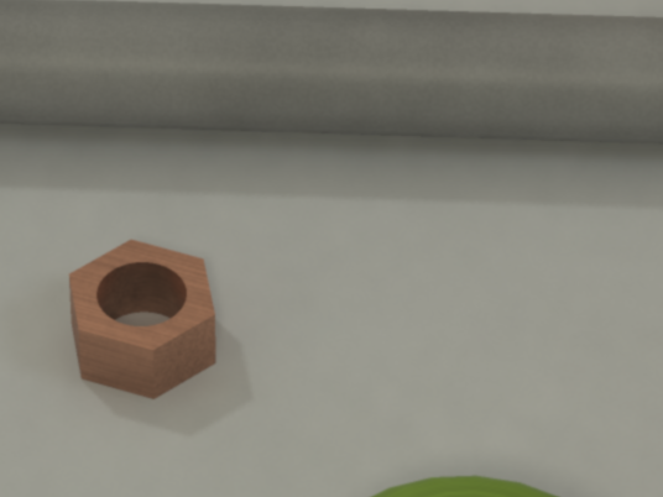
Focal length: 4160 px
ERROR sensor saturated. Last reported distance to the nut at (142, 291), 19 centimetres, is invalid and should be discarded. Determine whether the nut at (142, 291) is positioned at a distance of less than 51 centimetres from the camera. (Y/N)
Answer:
N.
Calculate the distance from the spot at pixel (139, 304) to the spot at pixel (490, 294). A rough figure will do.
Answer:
7 centimetres.
